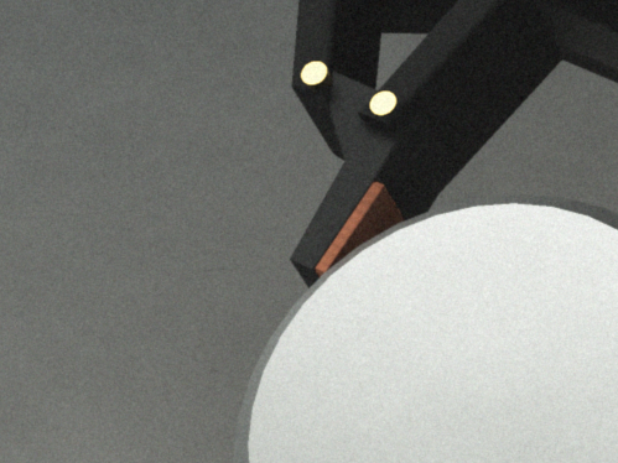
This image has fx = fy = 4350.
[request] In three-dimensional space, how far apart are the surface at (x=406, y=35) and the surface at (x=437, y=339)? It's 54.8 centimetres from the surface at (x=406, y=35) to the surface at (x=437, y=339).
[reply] The answer is 54.8 centimetres.
